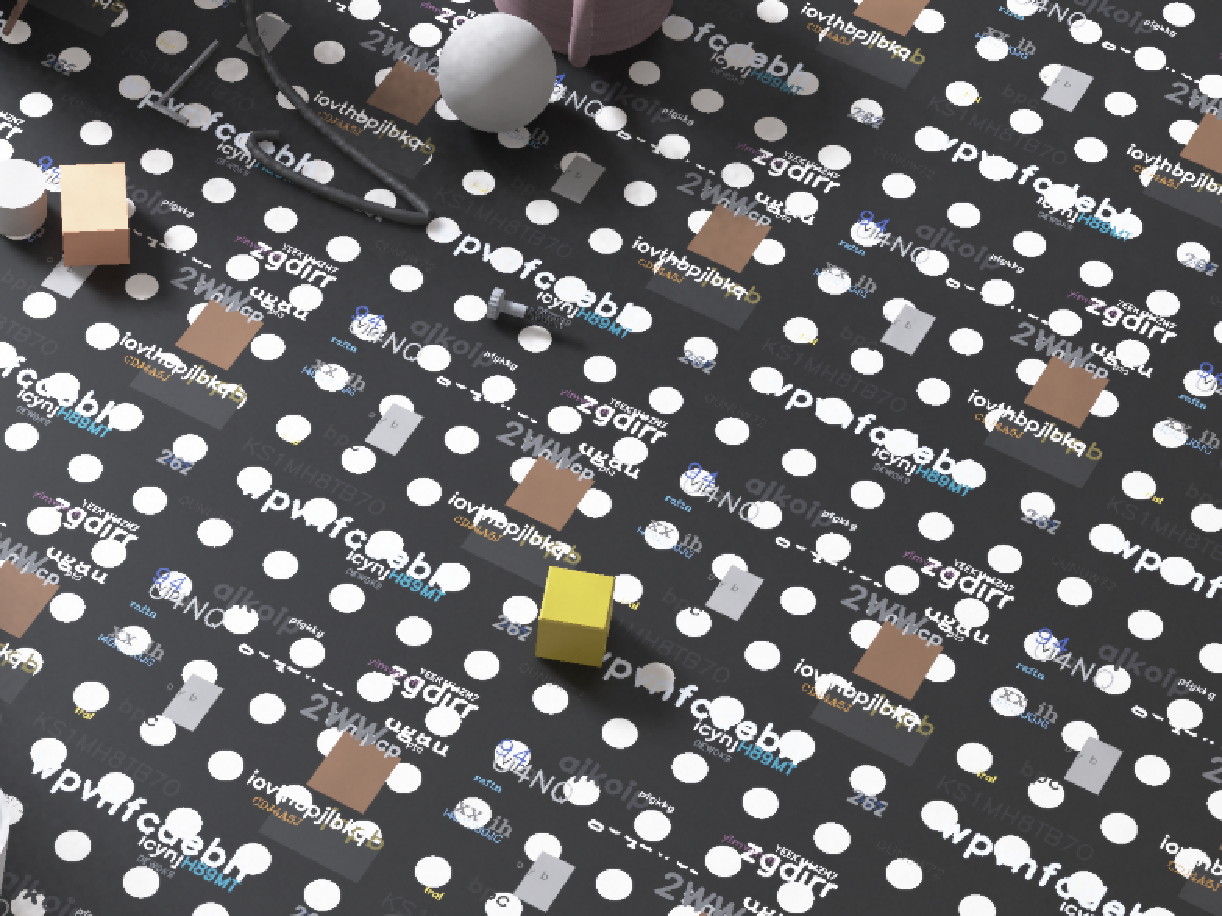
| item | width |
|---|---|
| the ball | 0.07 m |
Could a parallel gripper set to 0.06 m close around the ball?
Nope.
